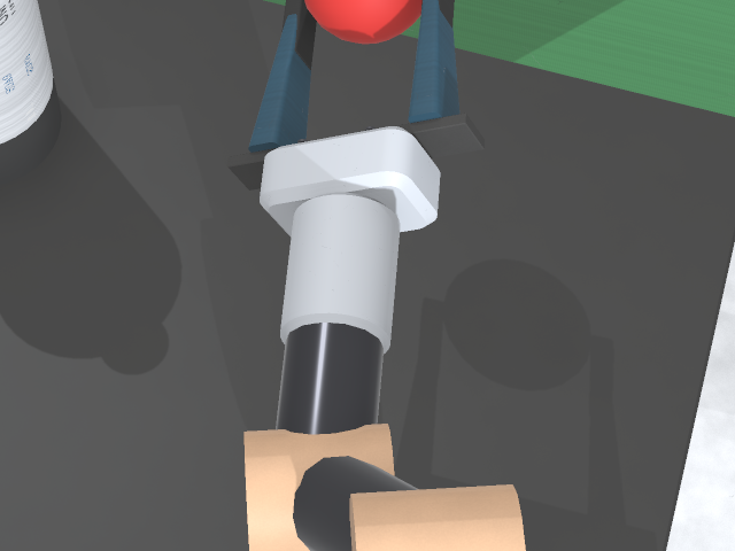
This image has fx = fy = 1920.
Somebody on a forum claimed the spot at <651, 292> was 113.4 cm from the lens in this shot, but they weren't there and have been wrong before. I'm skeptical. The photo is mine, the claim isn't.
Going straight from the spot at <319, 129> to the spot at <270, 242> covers 8.1 cm.
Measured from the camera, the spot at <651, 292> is 106.7 cm away.
